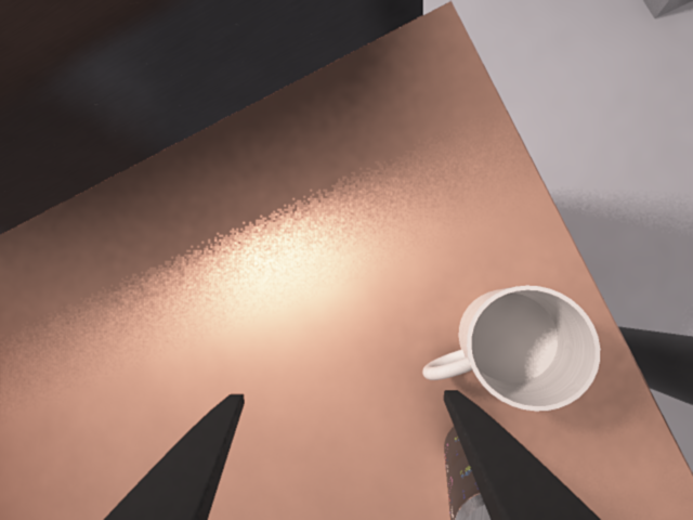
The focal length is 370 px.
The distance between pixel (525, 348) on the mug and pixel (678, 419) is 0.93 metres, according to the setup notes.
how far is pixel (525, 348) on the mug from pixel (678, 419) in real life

0.93 metres

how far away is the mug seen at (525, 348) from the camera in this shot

Around 0.255 metres

